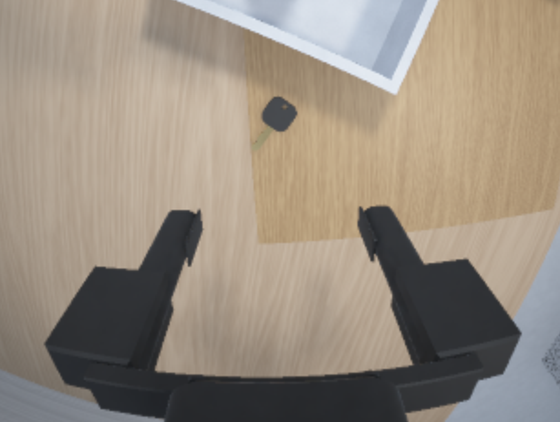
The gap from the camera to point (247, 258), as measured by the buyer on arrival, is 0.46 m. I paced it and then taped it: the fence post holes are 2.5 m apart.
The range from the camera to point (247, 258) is 0.46 m.
